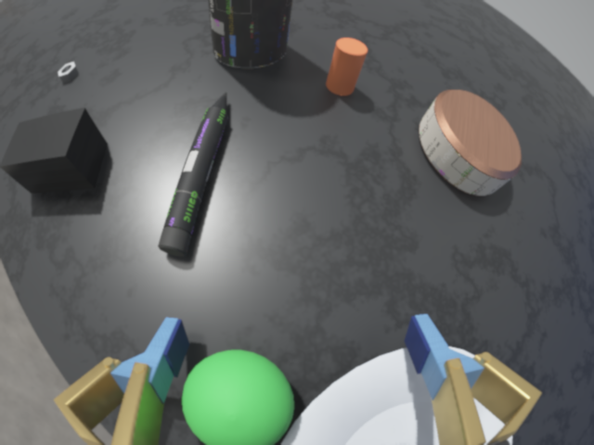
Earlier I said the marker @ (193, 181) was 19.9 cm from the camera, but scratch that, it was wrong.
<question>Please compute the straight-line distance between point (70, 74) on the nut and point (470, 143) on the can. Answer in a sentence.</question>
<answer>Going straight from point (70, 74) on the nut to point (470, 143) on the can covers 34.8 cm.</answer>
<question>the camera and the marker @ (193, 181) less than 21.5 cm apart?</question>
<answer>Yes.</answer>
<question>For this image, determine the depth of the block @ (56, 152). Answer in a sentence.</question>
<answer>The camera is separated from the block @ (56, 152) by 12.4 cm.</answer>
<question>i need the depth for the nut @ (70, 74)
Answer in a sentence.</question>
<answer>The depth of the nut @ (70, 74) is 19.1 cm.</answer>
